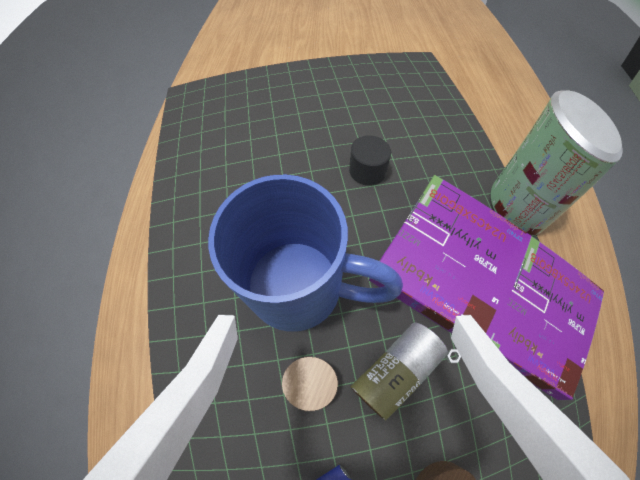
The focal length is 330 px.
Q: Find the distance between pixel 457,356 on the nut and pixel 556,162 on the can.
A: 155 mm.
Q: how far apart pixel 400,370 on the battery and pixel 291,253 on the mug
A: 119 mm.
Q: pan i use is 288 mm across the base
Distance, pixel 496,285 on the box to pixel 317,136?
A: 208 mm.
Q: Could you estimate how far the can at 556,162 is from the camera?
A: 176 mm.
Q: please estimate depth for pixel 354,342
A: 224 mm.
